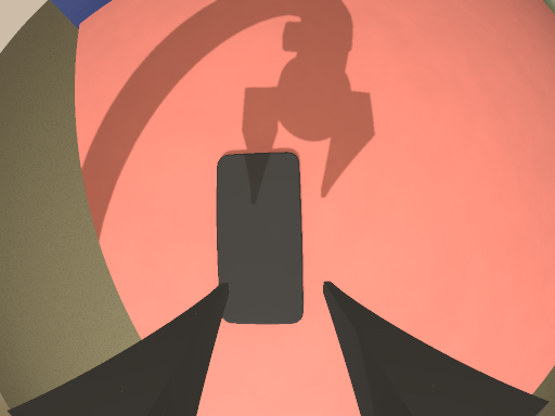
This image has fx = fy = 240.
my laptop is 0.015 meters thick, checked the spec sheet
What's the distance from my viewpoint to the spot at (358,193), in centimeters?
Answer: 19.4
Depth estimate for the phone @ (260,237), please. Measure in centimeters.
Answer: 18.4
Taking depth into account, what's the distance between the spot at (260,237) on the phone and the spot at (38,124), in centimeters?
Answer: 196.5
